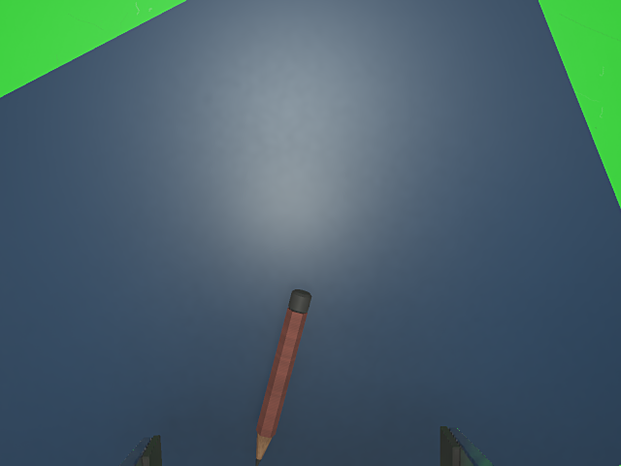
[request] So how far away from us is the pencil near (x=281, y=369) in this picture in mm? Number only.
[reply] 225
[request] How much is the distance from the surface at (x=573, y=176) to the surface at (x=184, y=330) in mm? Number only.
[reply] 187
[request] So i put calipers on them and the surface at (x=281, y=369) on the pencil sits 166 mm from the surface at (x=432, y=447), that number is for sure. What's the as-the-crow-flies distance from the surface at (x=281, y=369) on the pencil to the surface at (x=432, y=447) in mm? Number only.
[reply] 166
